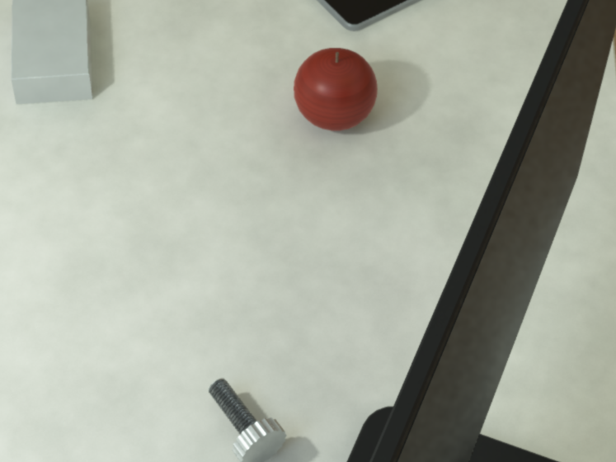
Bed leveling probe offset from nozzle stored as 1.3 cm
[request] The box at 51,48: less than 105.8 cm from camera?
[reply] No.
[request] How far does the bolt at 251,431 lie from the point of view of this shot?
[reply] 102.8 cm.
